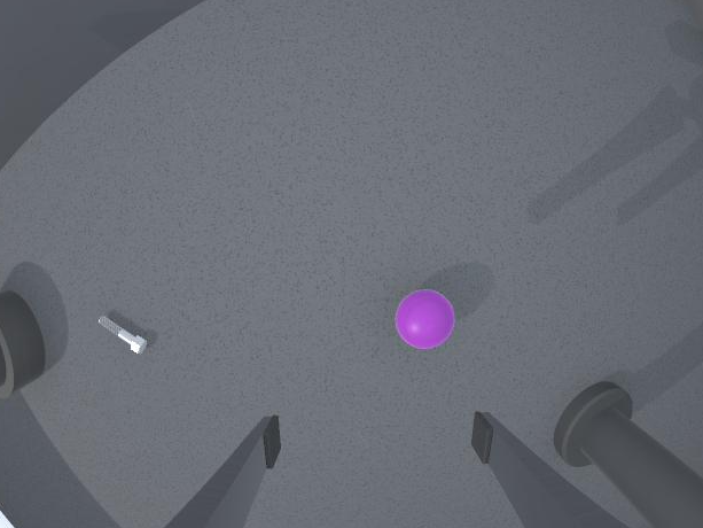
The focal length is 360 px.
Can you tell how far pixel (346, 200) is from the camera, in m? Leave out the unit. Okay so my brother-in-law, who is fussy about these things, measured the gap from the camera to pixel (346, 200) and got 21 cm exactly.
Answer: 0.21
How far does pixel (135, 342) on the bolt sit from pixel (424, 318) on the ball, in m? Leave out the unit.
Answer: 0.191
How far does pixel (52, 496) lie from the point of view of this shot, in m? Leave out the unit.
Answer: 0.246
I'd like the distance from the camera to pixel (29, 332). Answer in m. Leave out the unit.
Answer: 0.204
